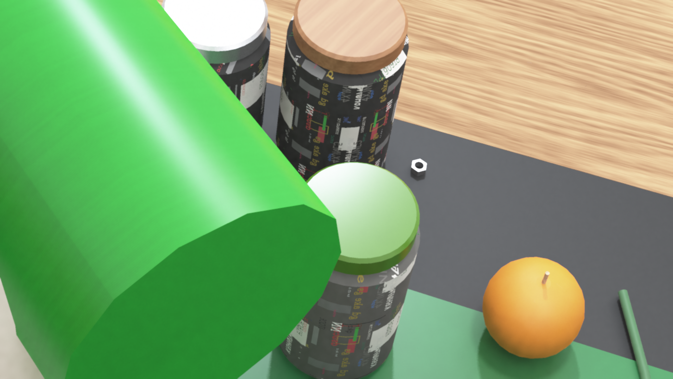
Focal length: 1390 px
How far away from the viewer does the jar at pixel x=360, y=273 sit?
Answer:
73.3cm
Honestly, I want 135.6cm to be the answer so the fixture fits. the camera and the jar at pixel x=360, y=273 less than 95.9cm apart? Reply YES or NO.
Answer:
YES
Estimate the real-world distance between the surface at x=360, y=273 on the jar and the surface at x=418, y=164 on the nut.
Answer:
21.2cm
